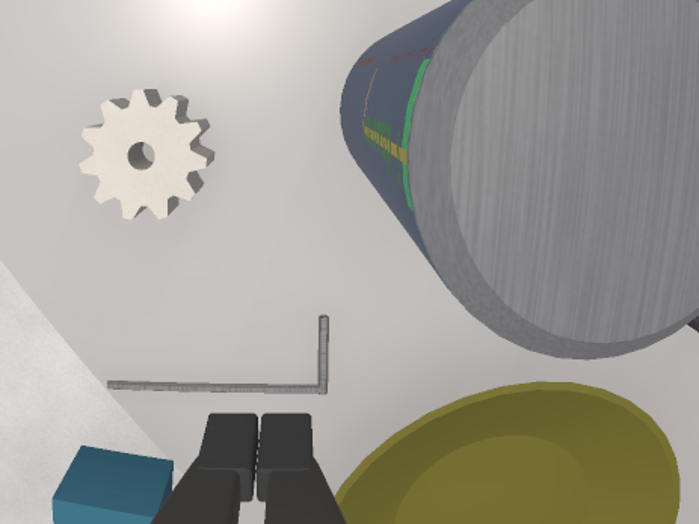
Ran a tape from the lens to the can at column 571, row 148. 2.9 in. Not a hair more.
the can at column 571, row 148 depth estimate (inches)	2.9
